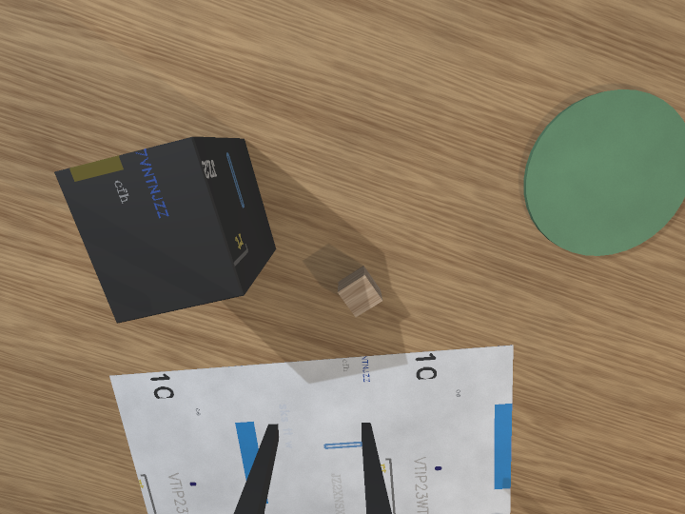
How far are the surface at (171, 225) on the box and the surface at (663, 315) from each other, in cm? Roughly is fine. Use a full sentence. Measured in 3D, the distance from the surface at (171, 225) on the box to the surface at (663, 315) is 32 centimetres.
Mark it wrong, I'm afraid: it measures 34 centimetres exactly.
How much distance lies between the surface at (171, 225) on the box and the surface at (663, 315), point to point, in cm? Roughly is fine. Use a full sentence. From the surface at (171, 225) on the box to the surface at (663, 315) it is 34 centimetres.
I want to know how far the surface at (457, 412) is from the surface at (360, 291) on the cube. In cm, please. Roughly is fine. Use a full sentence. The surface at (360, 291) on the cube and the surface at (457, 412) are 14 centimetres apart.
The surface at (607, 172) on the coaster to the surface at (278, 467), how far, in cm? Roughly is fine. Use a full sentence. Taking depth into account, the surface at (607, 172) on the coaster and the surface at (278, 467) are 33 centimetres apart.
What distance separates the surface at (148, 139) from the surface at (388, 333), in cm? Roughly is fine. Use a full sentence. A string stretched from the surface at (148, 139) to the surface at (388, 333) would measure 22 centimetres.
